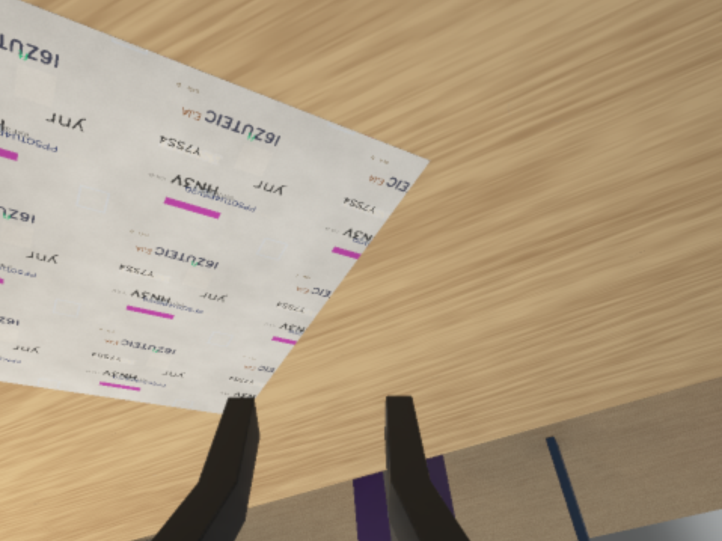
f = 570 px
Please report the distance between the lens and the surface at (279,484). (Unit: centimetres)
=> 61
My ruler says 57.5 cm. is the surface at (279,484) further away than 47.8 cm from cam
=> yes
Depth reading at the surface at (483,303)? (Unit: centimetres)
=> 37.8
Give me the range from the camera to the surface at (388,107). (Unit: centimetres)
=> 26
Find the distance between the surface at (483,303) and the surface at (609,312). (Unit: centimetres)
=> 9.6
